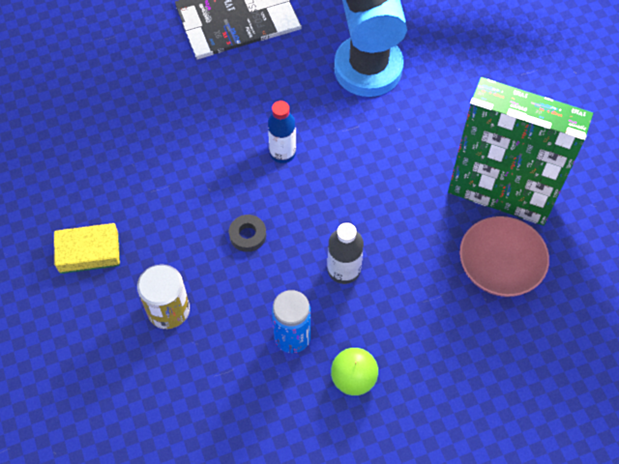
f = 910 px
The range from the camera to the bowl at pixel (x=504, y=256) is 1.64 m.
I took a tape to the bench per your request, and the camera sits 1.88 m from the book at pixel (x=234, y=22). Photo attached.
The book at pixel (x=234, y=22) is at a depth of 1.88 m.
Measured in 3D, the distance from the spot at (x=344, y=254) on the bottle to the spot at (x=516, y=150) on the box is 0.33 m.
